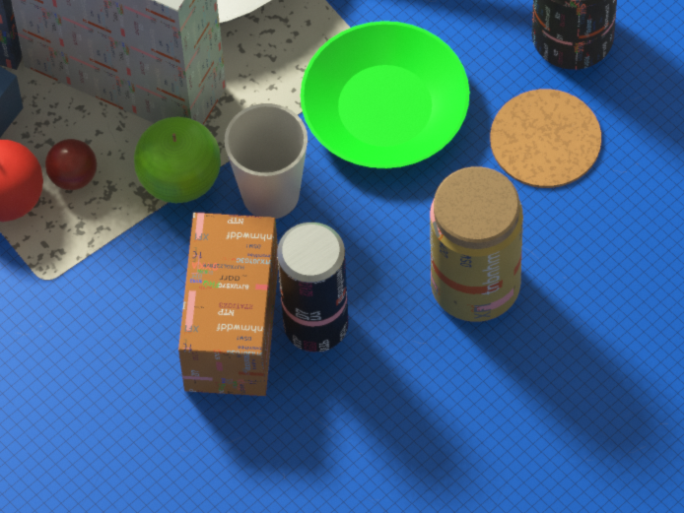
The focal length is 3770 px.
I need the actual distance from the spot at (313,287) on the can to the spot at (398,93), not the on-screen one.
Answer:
Around 0.28 m, point to point.
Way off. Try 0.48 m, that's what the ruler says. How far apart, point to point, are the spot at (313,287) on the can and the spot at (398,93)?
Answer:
0.48 m
